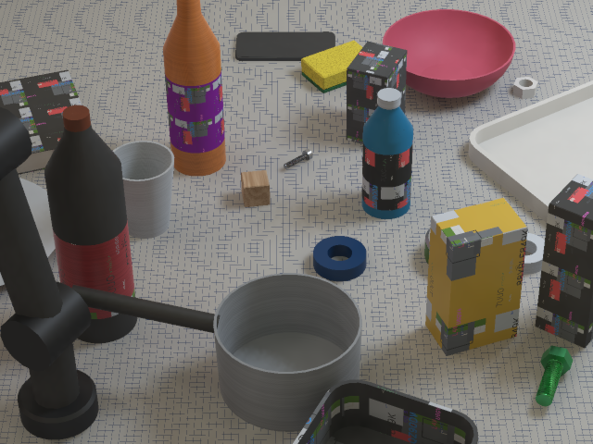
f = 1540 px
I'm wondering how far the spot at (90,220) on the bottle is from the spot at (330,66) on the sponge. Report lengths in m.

0.7 m

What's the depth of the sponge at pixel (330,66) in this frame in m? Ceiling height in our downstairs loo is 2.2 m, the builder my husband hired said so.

2.3 m

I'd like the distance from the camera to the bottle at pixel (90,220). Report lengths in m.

1.8 m

